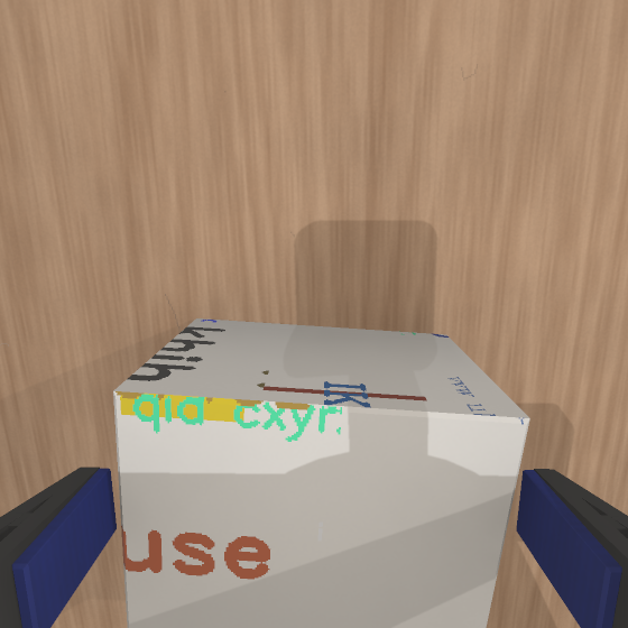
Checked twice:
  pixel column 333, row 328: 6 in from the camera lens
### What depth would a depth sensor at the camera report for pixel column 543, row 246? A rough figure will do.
~6 in.

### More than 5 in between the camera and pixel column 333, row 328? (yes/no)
Yes.

